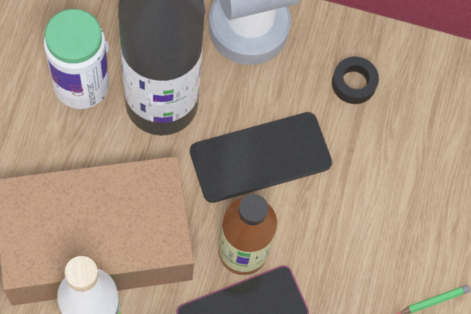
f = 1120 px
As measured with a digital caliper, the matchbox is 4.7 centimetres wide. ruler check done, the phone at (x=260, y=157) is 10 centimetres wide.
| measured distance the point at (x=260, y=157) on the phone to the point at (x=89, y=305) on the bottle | 42.8 centimetres |
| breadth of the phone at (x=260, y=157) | 10 centimetres |
